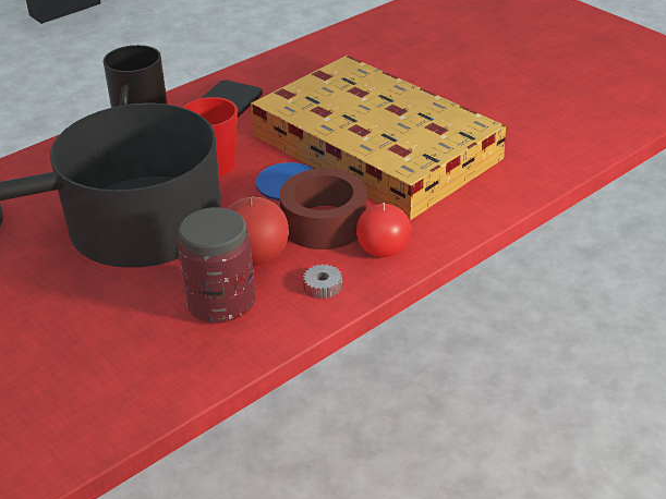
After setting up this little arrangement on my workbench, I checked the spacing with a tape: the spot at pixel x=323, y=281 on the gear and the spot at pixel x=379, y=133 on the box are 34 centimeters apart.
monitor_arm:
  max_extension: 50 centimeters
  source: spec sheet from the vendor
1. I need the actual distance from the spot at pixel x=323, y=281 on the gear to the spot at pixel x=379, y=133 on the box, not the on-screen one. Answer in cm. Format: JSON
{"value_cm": 34}
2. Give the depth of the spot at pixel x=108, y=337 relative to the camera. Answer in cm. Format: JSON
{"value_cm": 153}
